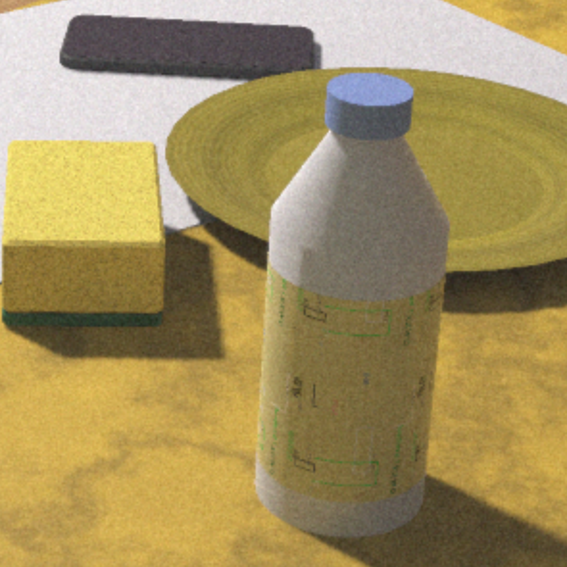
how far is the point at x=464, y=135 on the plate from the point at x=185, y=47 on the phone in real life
176 mm
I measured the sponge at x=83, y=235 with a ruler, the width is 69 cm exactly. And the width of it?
That 69 cm doesn't fit this picture. I'd estimate 69 mm.
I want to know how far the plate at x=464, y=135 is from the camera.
1095 mm
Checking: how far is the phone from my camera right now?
1187 mm
